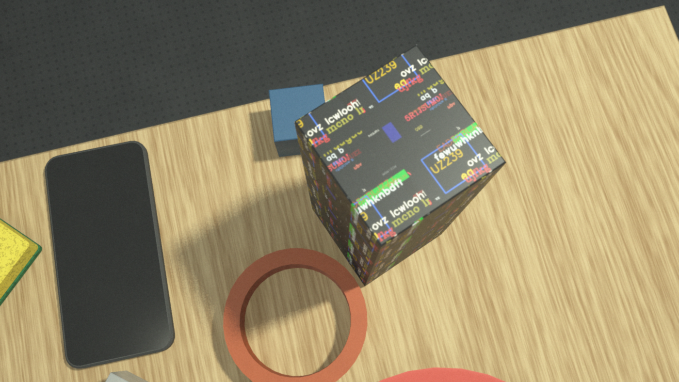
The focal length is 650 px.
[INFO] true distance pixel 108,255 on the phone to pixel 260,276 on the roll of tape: 11.4 cm
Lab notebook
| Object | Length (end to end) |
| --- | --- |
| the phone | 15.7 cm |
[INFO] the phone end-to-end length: 15.7 cm
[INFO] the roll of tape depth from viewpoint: 44.6 cm
